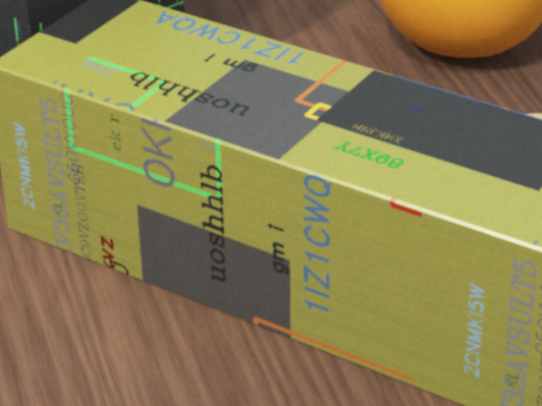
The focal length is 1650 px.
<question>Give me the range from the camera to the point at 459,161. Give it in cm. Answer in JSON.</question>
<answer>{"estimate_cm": 50.5}</answer>
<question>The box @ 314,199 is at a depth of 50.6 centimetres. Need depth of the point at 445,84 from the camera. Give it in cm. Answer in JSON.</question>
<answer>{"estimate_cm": 67.8}</answer>
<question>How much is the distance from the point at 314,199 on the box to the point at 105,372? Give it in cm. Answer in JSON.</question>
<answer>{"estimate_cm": 9}</answer>
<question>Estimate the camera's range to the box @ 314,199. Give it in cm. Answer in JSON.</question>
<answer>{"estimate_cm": 50.6}</answer>
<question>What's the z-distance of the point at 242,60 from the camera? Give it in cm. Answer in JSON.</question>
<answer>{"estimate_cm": 55.8}</answer>
